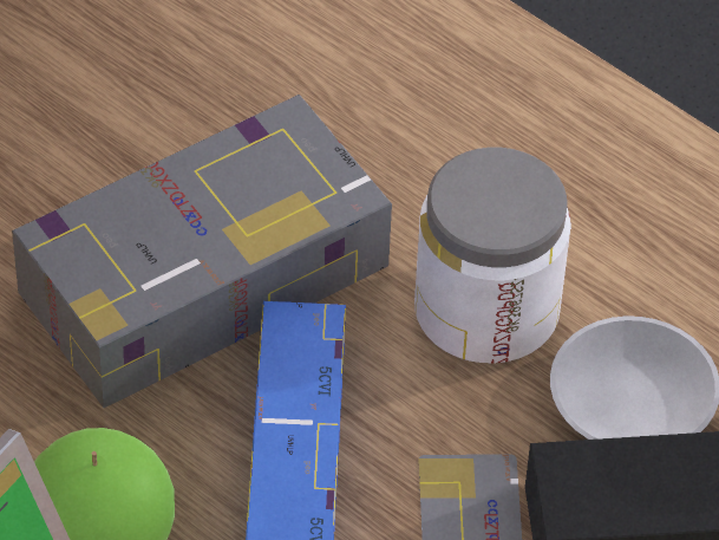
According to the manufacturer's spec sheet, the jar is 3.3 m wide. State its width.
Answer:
I think there's been a mix-up: it looks like 0.08 m, not 3.3 m.
